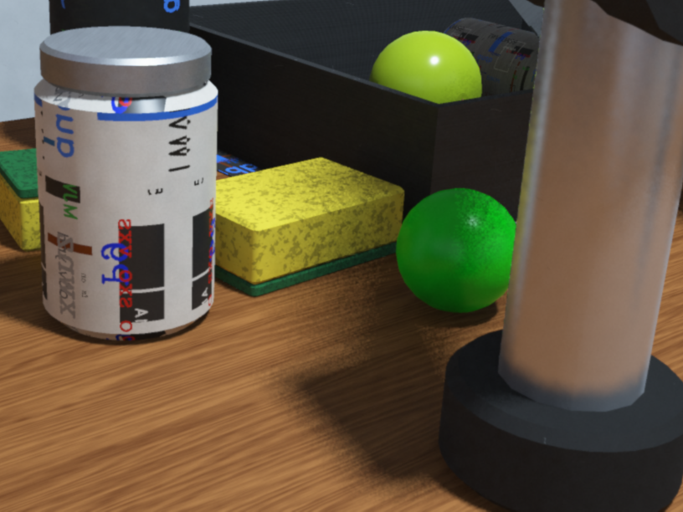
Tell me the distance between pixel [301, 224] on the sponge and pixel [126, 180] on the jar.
My estimate is 11cm.

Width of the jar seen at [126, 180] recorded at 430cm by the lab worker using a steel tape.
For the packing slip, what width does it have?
That 430cm doesn't fit this picture. I'd estimate 7.3cm.

